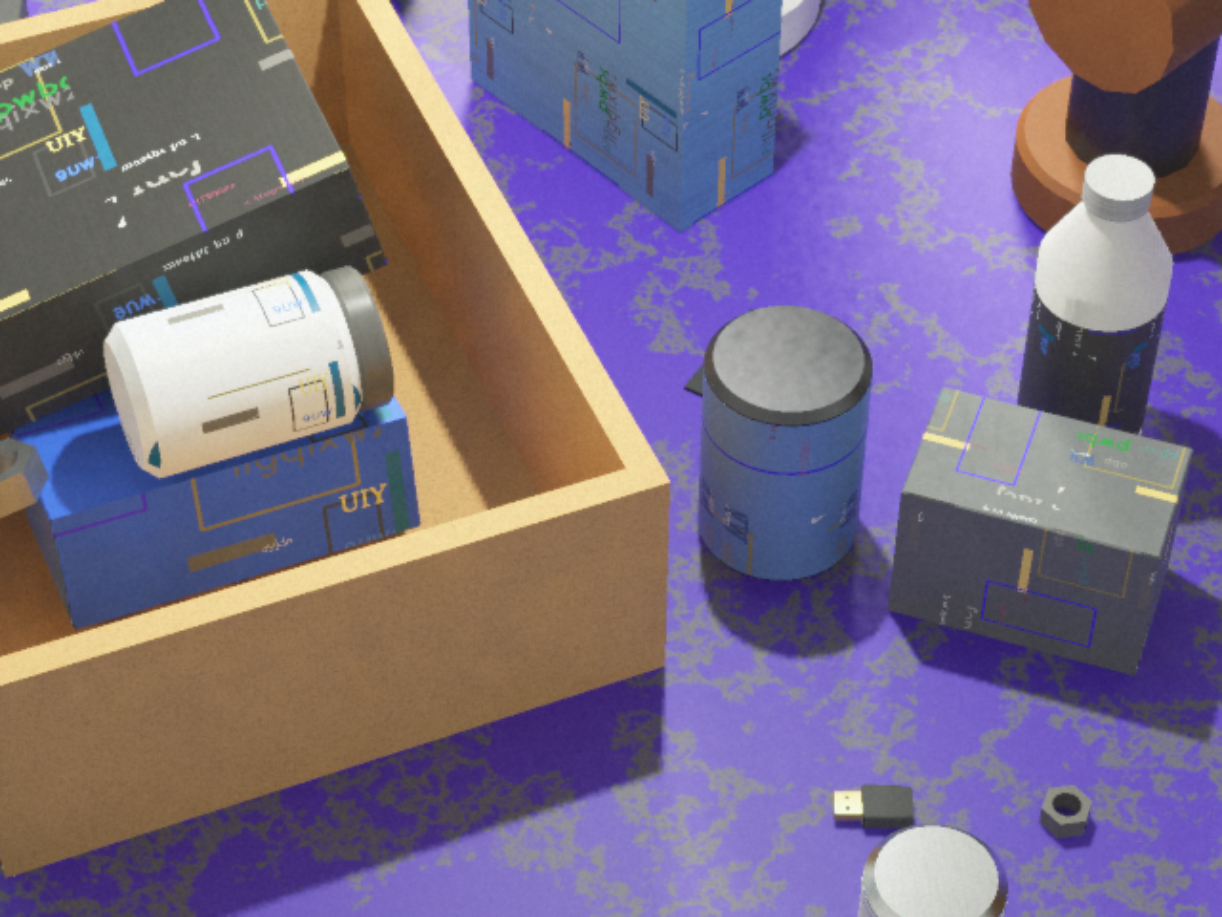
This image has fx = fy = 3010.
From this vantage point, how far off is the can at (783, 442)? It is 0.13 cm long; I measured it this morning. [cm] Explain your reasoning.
0.13 cm can't be right, so I'll go by the picture.
Real size: about 12.5 cm
Edge pixels: (779, 580), (790, 307)
Size in pixels = sqrt((790 - 779)^2 + (580 - 307)^2) = 273 px
Depth = focal length * real size / size in pixels = 3010 * 12.5 / 273 = 137.8 cm
